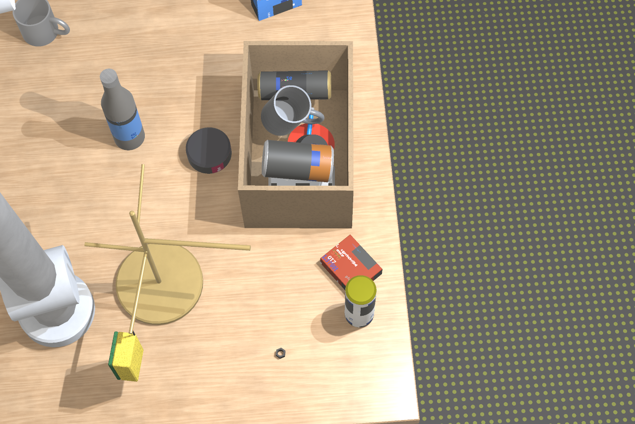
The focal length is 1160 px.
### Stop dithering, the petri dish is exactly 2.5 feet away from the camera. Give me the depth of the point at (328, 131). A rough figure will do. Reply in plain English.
That's 7 feet.

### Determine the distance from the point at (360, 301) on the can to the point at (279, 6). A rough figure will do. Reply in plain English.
Estimated: 2 feet.

